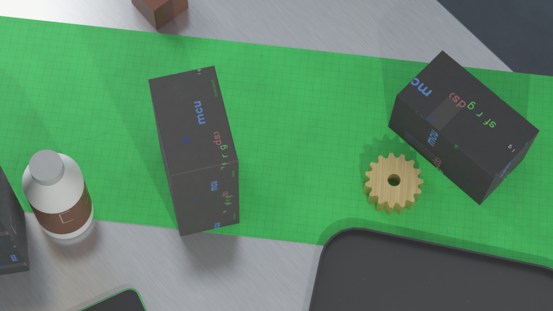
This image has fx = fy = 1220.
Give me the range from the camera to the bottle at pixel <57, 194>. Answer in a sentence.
The camera is 1102 millimeters from the bottle at pixel <57, 194>.
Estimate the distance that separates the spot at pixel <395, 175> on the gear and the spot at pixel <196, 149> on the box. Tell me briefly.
Just about 243 millimeters.
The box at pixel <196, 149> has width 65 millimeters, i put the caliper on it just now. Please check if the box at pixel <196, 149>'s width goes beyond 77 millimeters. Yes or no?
No
